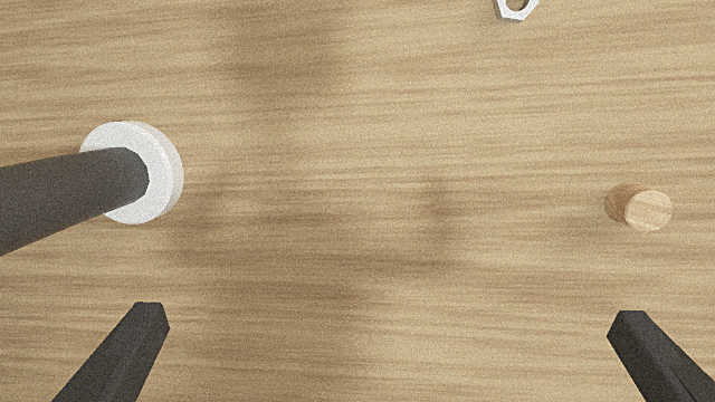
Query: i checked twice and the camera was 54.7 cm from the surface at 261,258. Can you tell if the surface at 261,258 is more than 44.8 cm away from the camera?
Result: Yes
